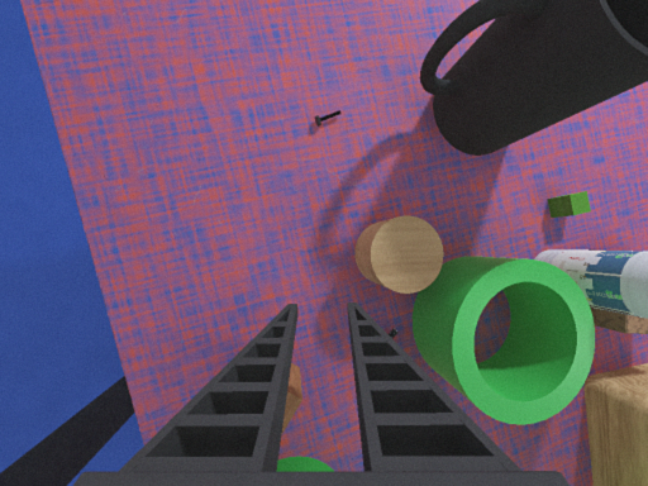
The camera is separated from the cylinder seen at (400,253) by 6in.
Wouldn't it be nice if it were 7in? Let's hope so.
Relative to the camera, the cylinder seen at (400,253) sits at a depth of 6in.
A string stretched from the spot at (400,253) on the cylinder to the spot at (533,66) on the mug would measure 5in.
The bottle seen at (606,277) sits 6in from the camera.
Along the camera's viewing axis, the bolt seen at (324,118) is 7in out.
